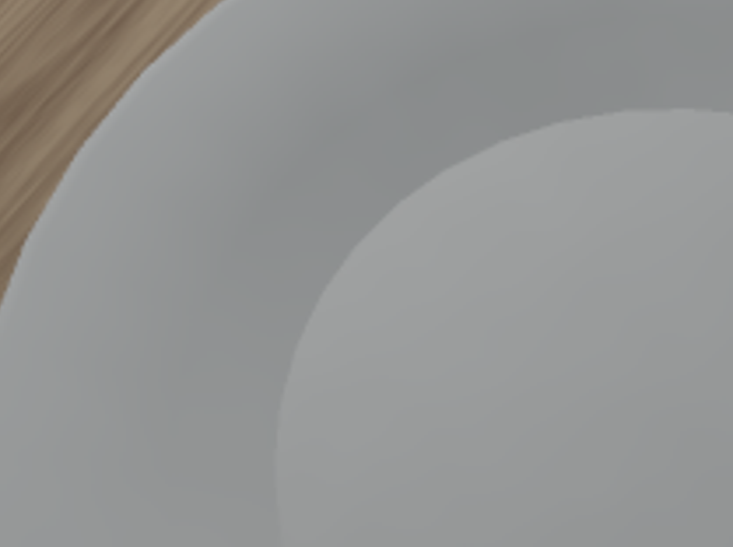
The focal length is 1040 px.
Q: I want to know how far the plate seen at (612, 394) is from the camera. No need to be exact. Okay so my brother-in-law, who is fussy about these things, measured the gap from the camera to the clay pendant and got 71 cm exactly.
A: Estimated at 19 cm.
